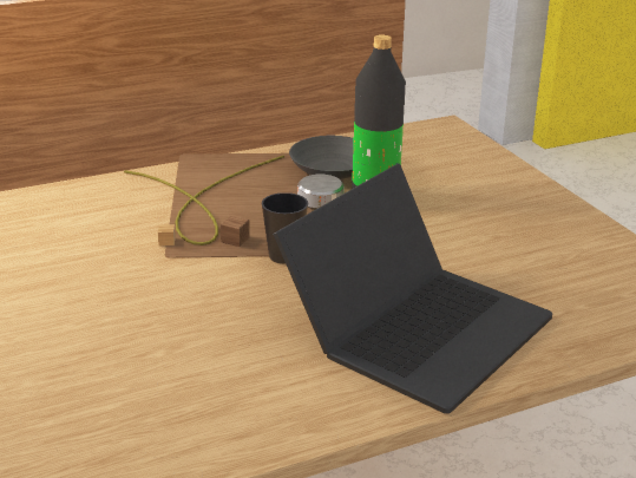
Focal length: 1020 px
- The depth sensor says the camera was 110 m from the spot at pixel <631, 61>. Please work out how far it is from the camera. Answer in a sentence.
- I think there's been a mix-up: it looks like 4 m, not 110 m.
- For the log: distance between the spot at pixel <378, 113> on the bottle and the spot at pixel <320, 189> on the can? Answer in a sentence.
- It's about 0.18 m.
